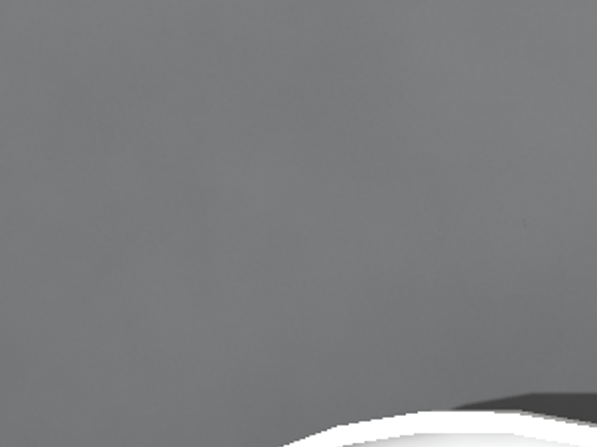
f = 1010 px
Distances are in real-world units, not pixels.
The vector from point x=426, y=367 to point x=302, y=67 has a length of 6.5 centimeters.
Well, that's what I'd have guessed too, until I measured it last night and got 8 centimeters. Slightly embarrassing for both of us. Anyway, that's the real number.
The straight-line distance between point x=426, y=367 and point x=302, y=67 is 8 centimeters.
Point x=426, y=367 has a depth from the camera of 25 centimeters.
